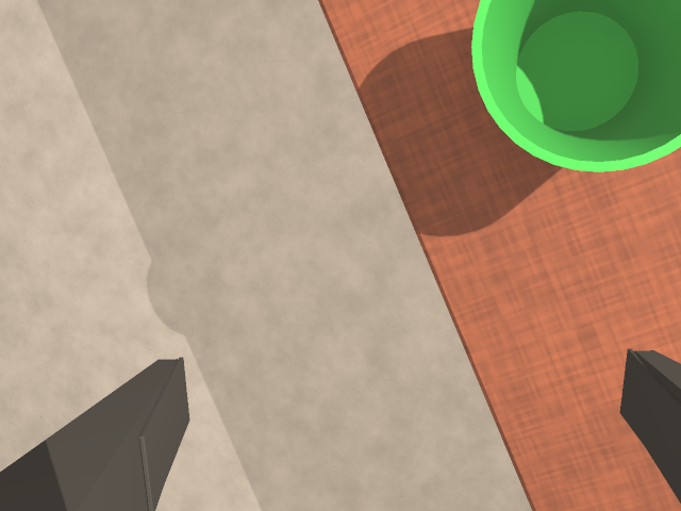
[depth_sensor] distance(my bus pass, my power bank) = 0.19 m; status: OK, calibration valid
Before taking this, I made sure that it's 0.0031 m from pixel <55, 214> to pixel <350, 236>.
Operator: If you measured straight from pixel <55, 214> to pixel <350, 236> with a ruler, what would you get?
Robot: It looks closer to 0.583 m, so I'd double-check that 0.0031 m.
